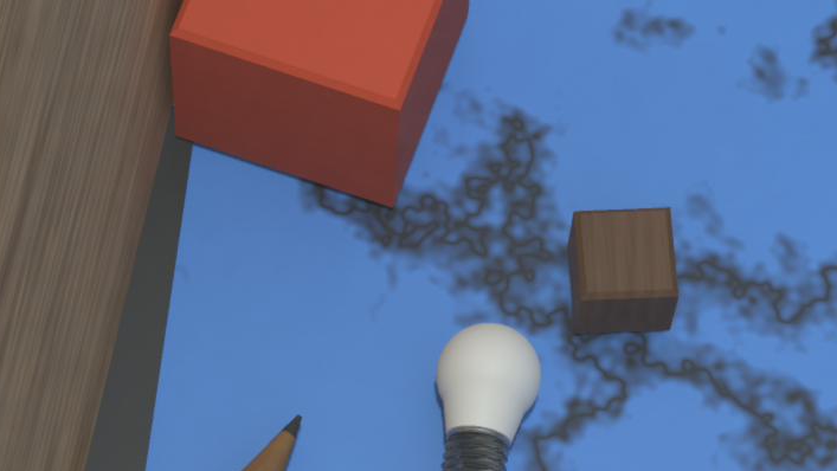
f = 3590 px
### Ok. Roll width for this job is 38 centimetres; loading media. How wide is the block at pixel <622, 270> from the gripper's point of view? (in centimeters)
1.9

